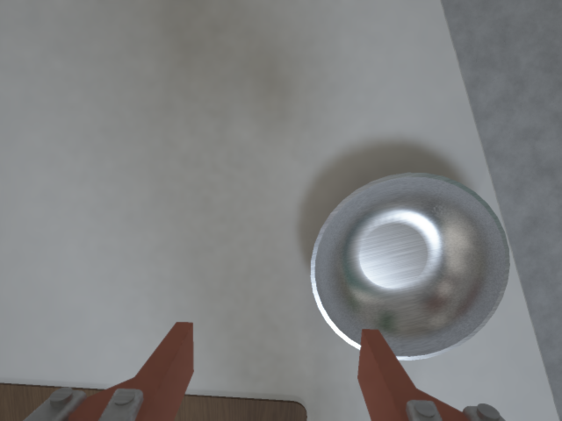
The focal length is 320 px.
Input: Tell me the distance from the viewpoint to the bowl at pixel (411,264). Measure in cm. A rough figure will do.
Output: About 26 centimetres.
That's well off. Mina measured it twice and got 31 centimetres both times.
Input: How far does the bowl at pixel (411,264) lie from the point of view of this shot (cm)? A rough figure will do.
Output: 31 centimetres.
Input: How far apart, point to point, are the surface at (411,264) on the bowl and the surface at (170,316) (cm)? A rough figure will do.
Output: About 25 centimetres.
